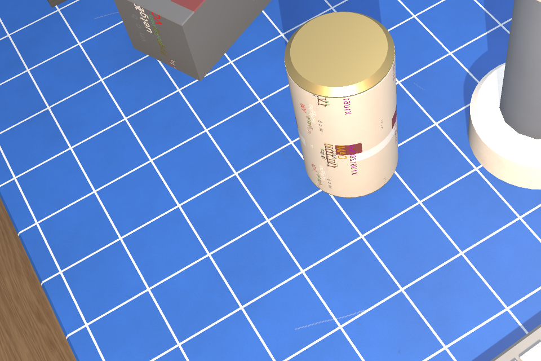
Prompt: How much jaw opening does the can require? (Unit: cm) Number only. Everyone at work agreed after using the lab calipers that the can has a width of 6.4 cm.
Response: 6.4

